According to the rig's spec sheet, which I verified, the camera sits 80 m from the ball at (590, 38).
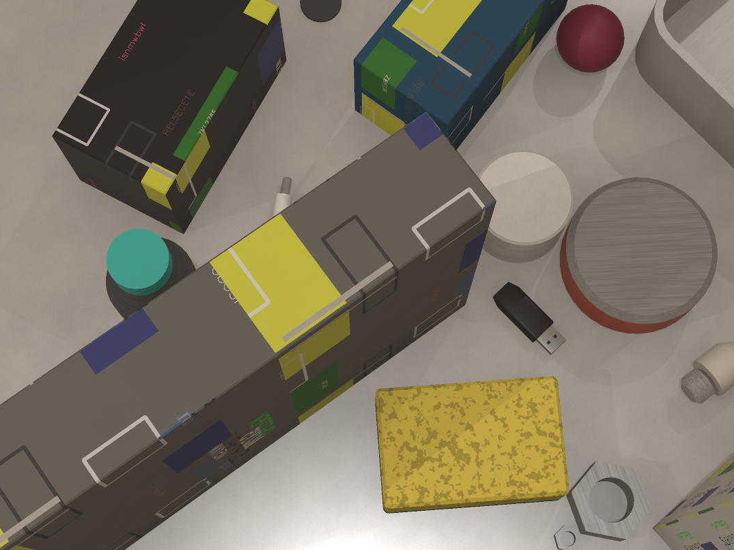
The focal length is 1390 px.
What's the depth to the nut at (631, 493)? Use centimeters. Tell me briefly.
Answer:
About 75.2 cm.
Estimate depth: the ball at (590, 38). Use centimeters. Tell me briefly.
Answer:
80 m can't be right. It looks like about 79.6 cm.
